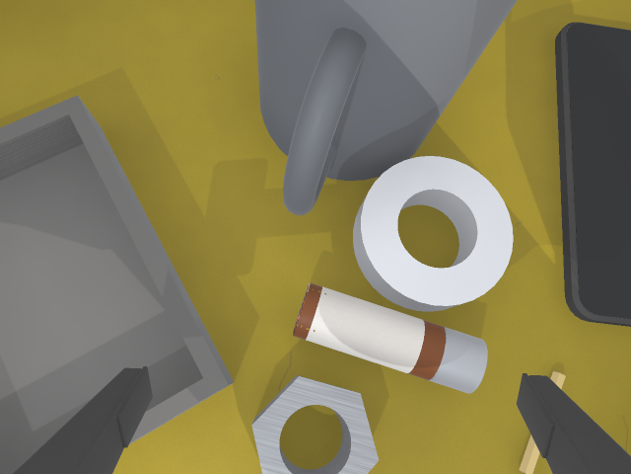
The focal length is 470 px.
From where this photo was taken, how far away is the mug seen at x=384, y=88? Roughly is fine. The camera depth at the mug seen at x=384, y=88 is 0.14 m.
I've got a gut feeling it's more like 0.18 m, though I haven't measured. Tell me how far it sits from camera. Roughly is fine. The depth of the mug seen at x=384, y=88 is 0.14 m.
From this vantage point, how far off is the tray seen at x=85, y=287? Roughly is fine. Along the camera's viewing axis, the tray seen at x=85, y=287 is 0.18 m out.
